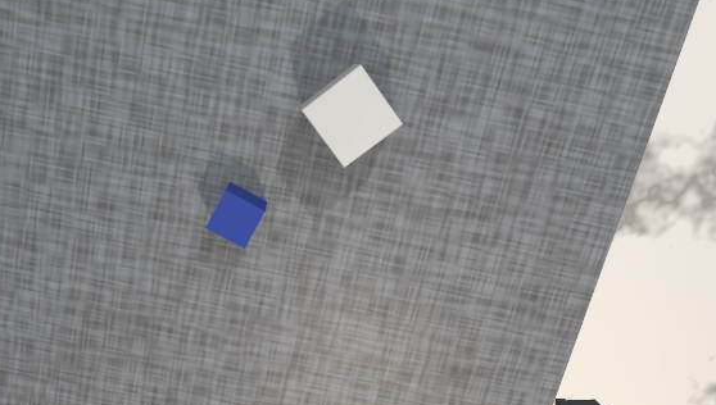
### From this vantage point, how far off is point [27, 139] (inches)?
Point [27, 139] sits about 14.8 inches away.

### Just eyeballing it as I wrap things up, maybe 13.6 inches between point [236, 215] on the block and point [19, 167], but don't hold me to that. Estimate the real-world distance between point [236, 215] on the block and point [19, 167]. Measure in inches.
It comes to 5.7 inches.

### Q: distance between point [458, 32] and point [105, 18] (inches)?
That's roughly 8.2 inches.

